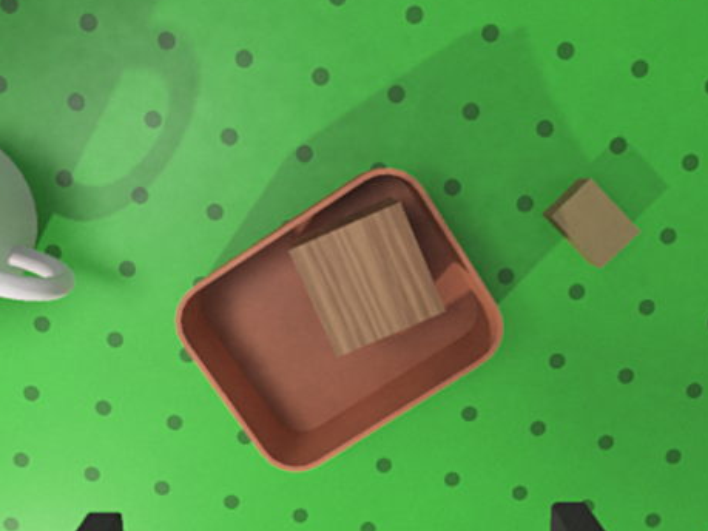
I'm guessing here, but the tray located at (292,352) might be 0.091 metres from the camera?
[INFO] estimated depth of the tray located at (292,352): 0.328 metres.
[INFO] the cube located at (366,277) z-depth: 0.272 metres.
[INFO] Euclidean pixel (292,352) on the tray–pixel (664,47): 0.234 metres.
